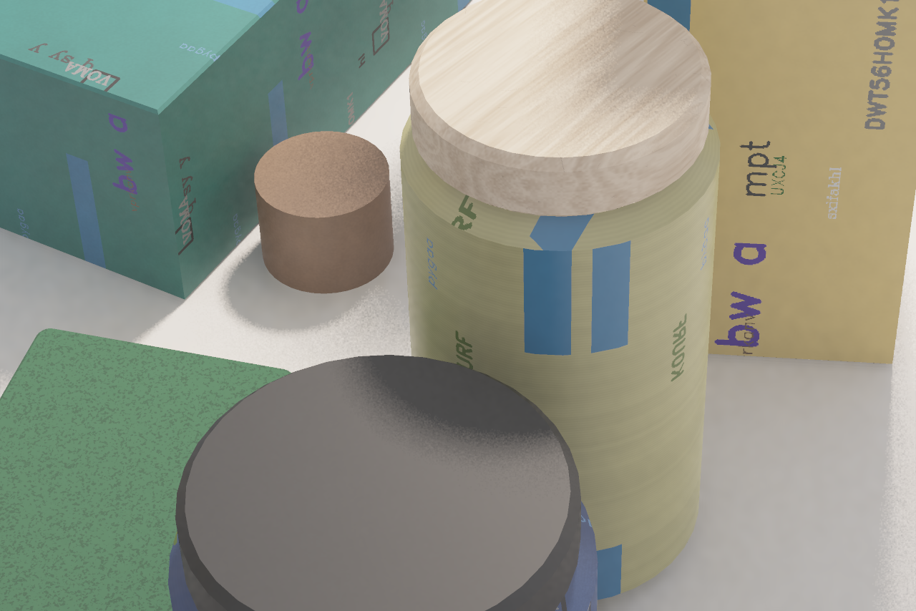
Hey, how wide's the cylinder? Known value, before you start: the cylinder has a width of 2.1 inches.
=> 2.1 inches
